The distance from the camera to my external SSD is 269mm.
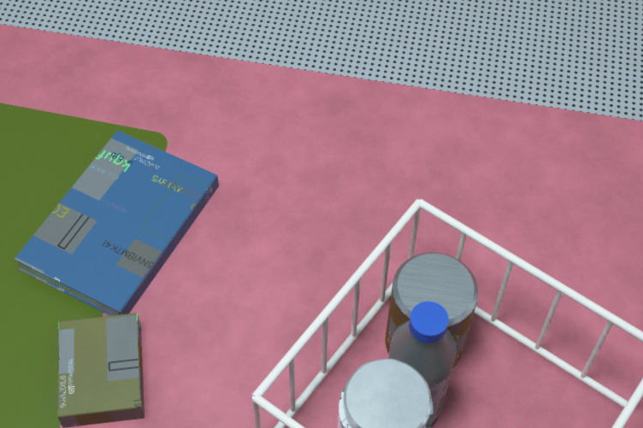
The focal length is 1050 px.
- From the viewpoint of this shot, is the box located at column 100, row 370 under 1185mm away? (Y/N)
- Y.
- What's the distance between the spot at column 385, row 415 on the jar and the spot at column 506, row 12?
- It comes to 1709mm.
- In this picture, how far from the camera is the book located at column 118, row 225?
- It's about 1044mm away.
